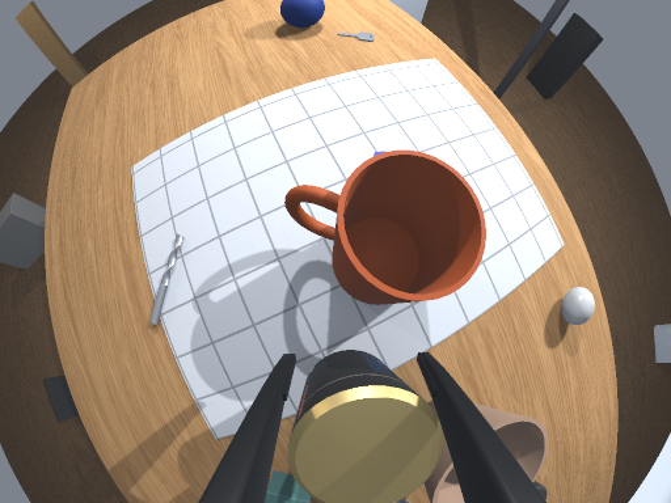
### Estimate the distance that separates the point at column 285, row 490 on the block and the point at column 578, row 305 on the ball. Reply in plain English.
approx 32.9cm

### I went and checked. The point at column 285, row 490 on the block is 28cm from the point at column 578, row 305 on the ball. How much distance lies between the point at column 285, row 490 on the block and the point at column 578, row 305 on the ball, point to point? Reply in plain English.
You said it's 28cm.

